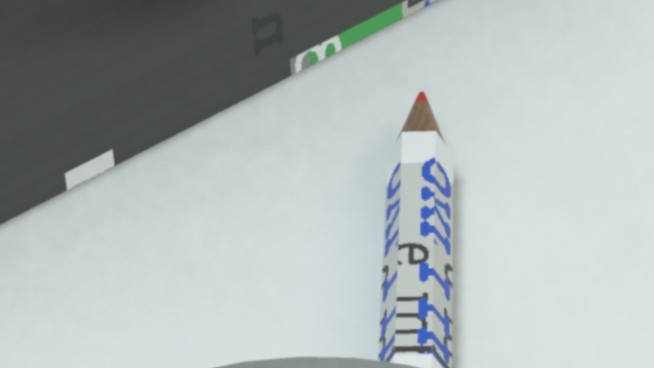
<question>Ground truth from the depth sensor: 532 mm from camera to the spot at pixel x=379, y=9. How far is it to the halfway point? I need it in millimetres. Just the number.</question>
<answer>266</answer>
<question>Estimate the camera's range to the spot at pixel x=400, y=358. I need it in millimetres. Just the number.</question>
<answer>432</answer>
